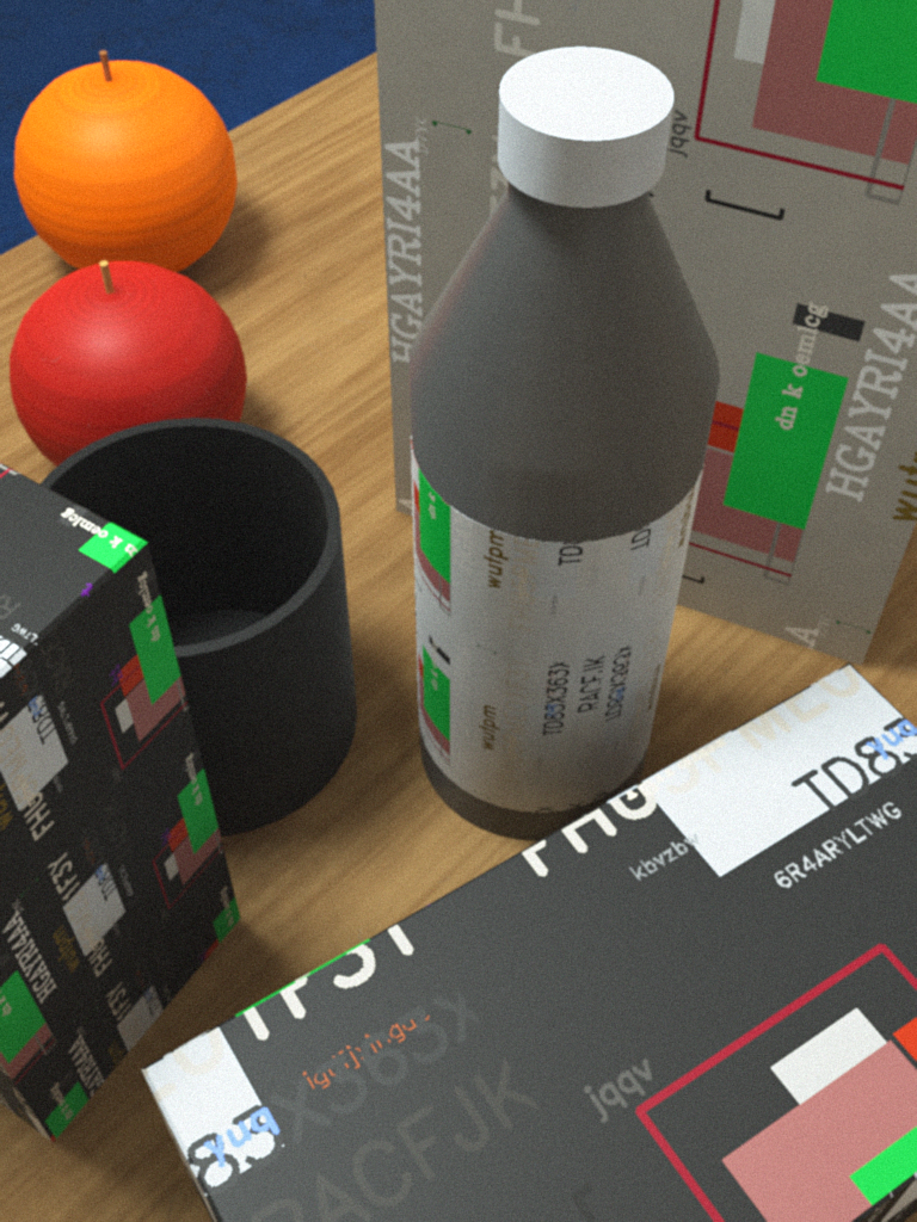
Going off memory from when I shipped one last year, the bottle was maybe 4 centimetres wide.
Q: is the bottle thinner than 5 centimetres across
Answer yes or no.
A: No.
